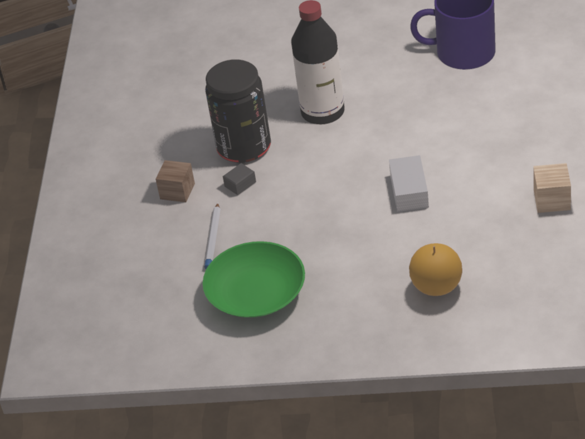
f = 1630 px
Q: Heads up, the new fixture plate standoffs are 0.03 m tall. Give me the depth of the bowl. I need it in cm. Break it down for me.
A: Actual span ≈ 13.0 cm
Endpoints: (203, 279), (304, 279)
Span in pixels = 304 - 203 = 101 px
Distance from the camera = focal length * actual span / span in pixels = 1630 * 13.0 / 101 = 209.8 cm
